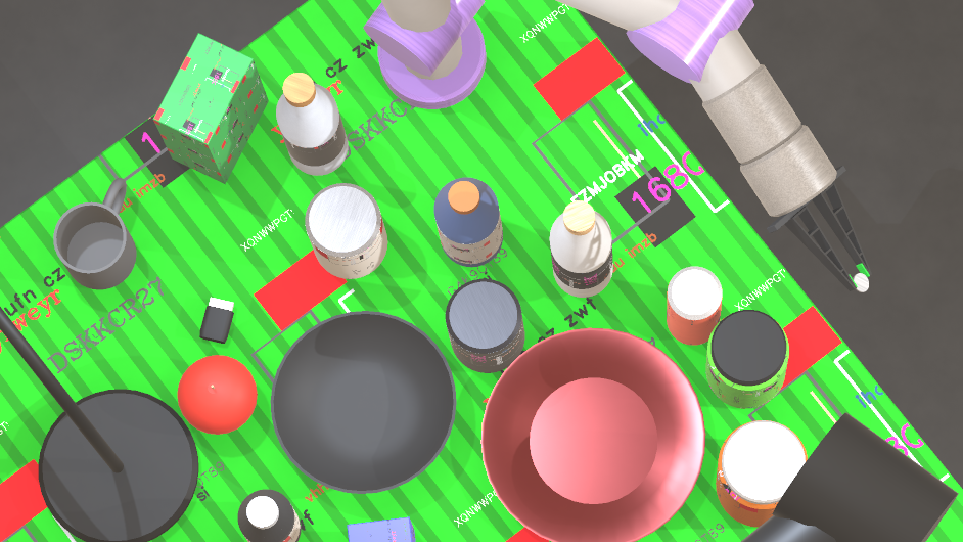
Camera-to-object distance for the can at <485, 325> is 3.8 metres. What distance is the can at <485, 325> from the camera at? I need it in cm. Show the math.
Depth = 380.0 cm (as stated)
Answer: 380.0 cm
